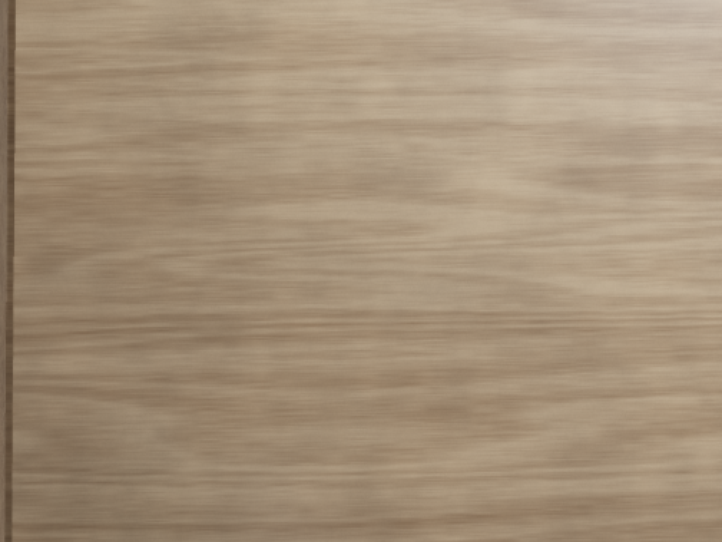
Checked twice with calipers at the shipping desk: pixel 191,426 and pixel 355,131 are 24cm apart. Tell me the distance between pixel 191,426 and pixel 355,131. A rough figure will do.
24cm.
